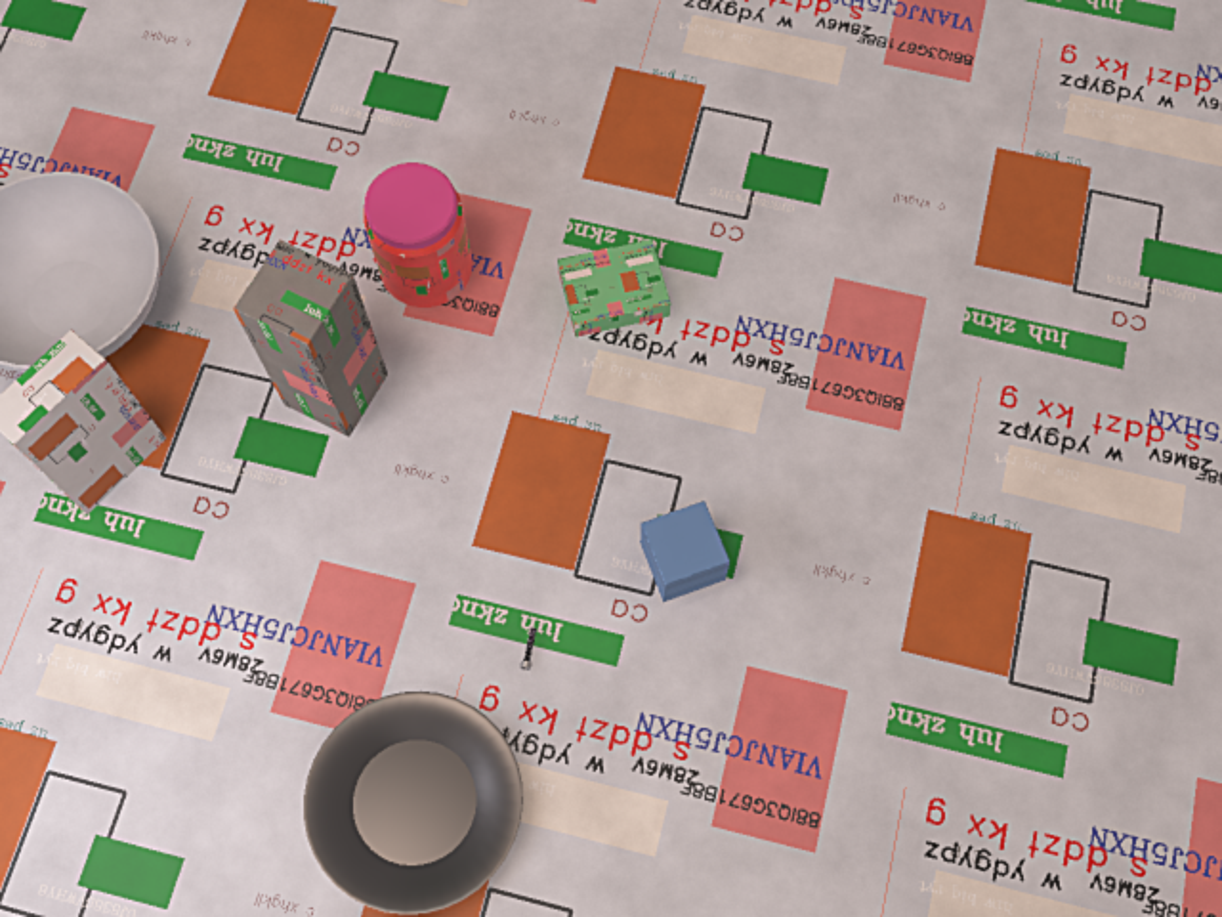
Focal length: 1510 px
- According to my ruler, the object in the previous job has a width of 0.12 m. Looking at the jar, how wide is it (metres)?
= 0.08
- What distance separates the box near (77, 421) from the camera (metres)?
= 1.21
